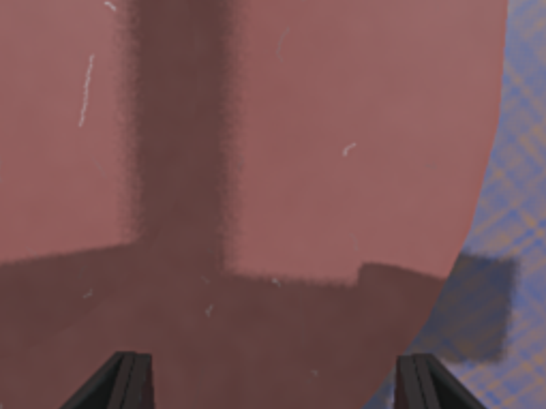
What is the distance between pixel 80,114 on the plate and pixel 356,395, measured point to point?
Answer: Roughly 7.4 centimeters.
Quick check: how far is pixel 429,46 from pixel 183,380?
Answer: That's roughly 8.2 centimeters.
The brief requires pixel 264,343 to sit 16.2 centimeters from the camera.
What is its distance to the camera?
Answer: Close to 15.9 centimeters.
